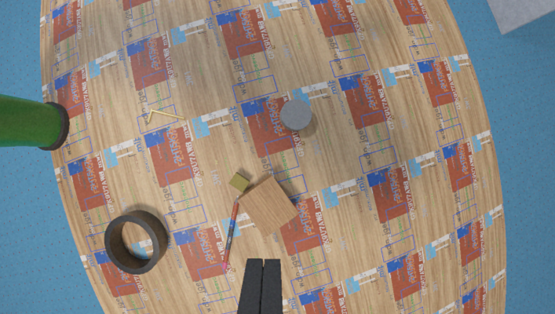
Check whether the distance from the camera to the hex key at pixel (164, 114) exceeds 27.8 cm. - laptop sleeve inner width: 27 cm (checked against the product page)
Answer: yes
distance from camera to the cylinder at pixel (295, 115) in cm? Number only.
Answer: 42.8
